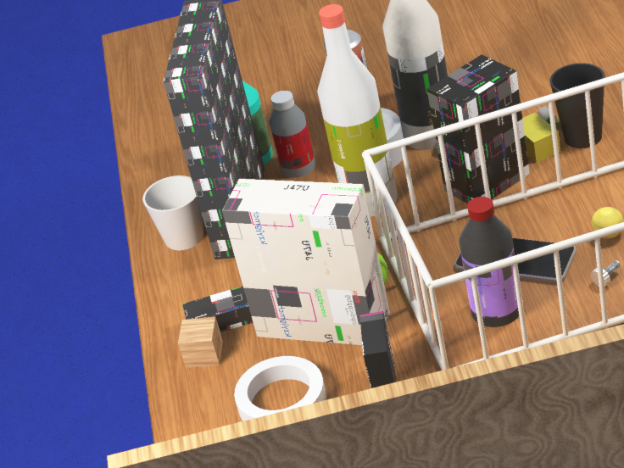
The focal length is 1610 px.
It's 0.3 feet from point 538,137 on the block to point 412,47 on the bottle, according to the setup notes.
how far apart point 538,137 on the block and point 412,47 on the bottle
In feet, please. 0.3
